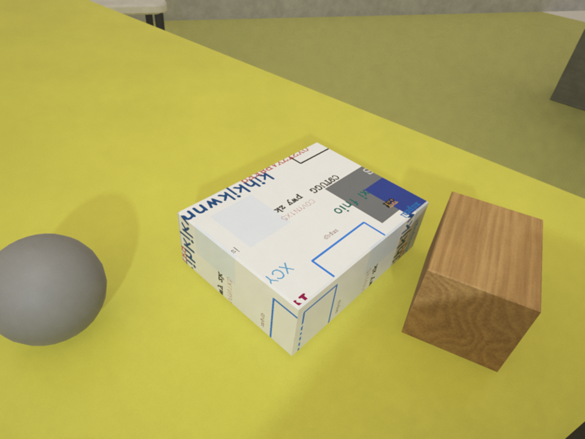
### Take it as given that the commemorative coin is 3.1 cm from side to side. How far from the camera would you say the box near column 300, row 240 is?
17.2 cm

